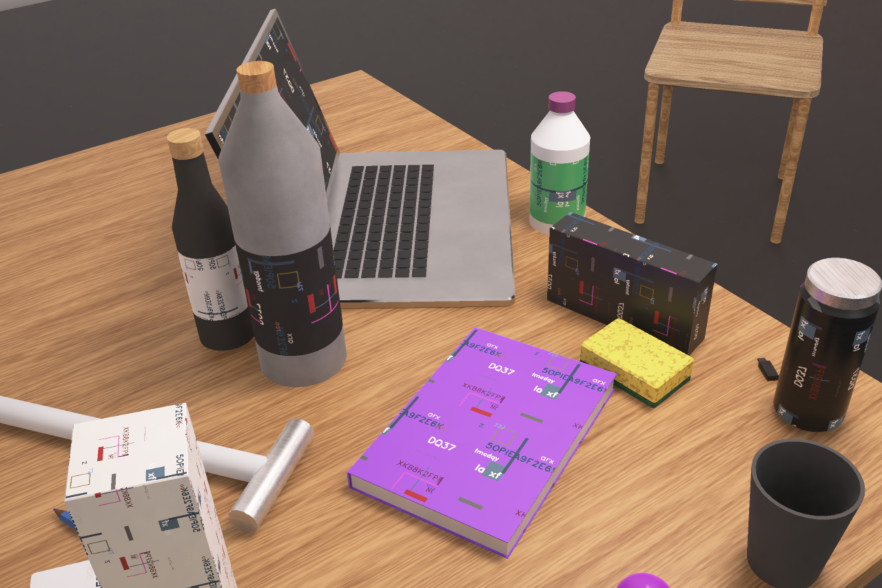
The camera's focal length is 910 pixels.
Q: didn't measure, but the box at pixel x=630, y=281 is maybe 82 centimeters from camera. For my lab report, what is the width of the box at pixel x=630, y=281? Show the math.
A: Depth ≈ 91.9 cm
Edges: (614, 320), (643, 238)
Apparent span = sqrt((643 - 614)^2 + (320 - 238)^2) = 87 px
Real span = depth * apparent span / focal length = 91.9 * 87 / 910 = 8.8 cm
